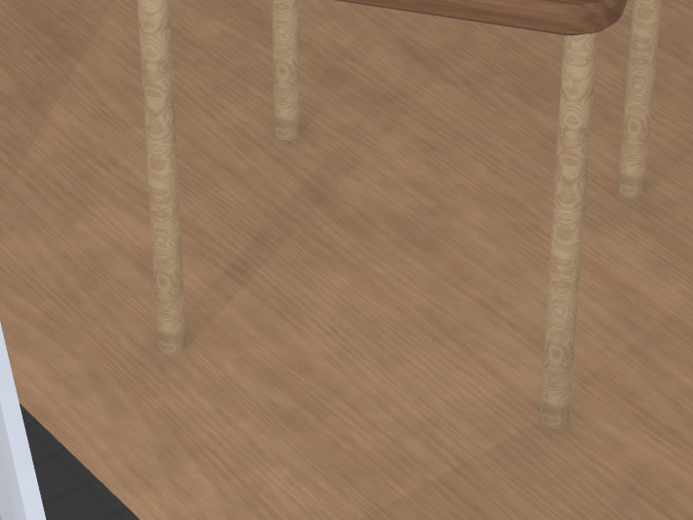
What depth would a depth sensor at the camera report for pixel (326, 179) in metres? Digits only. 2.61
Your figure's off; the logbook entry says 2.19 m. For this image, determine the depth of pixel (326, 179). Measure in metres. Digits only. 2.19
